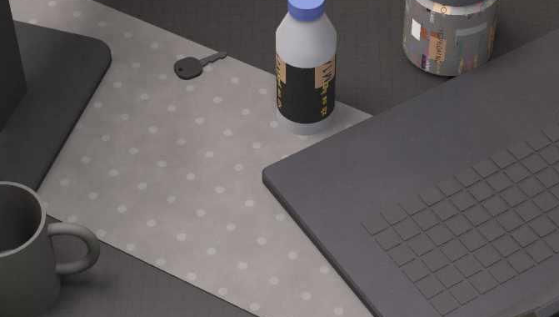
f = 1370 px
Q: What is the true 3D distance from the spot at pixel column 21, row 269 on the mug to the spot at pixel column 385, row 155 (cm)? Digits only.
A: 32.7
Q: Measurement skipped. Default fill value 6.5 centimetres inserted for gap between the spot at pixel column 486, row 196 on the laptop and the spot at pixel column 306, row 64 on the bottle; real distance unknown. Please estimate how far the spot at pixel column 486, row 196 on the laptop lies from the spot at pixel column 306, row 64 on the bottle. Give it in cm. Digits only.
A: 18.5
